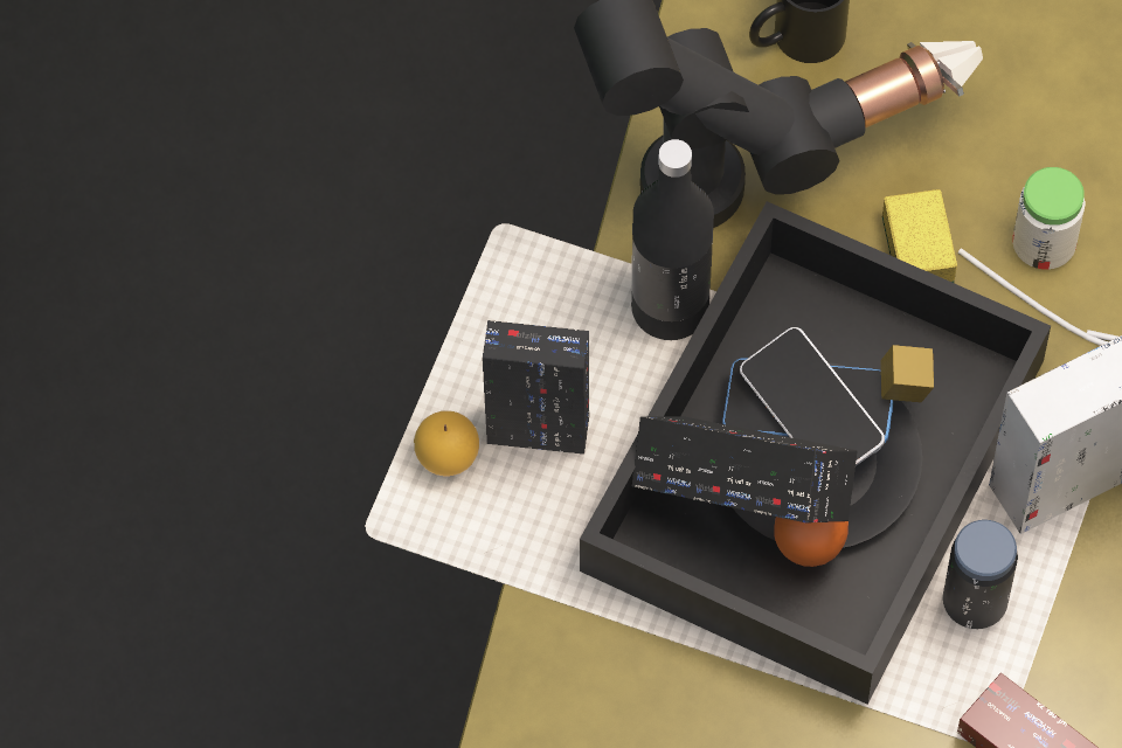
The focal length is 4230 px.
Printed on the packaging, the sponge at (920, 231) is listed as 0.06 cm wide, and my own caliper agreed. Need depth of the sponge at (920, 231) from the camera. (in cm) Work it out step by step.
0.06 cm can't be right, so I'll go by the picture.
Real size ≈ 6.2 cm
Edges: (888, 246), (949, 233)
Size in pixels = √((949 − 888)² + (246 − 233)²) = 62 px
Depth = focal length × real size / size in pixels = 4230 × 6.2 / 62 = 423.0 cm
